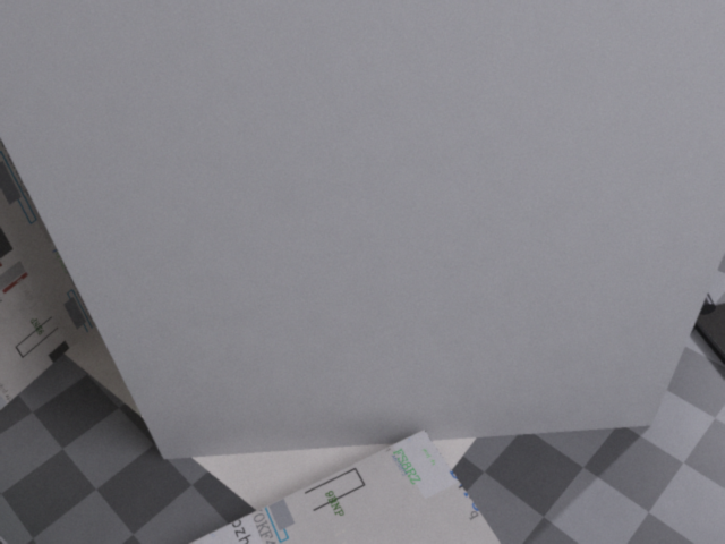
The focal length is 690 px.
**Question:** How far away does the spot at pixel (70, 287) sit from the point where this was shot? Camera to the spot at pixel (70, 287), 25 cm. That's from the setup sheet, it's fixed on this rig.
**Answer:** 25 cm

